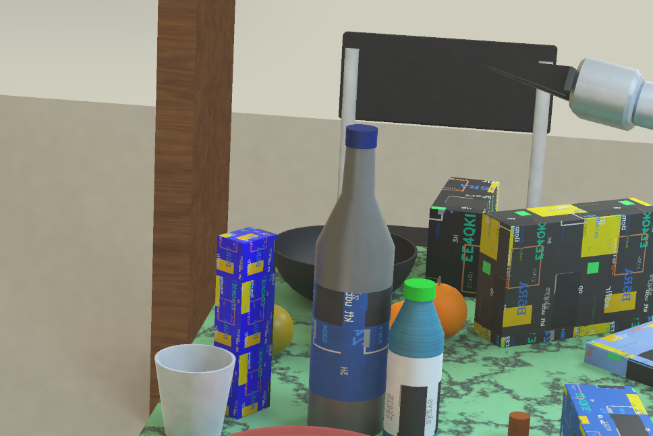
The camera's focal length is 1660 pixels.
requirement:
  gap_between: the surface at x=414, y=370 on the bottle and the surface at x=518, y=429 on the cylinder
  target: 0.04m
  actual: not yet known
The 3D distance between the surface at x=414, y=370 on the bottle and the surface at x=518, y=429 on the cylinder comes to 0.13m.
